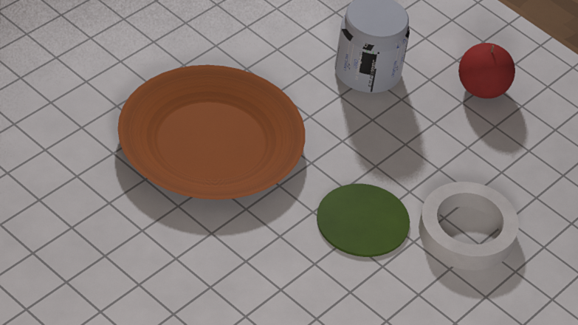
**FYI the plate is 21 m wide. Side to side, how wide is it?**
It looks closer to 21 cm, so I'd double-check that 21 m.

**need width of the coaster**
10 cm.

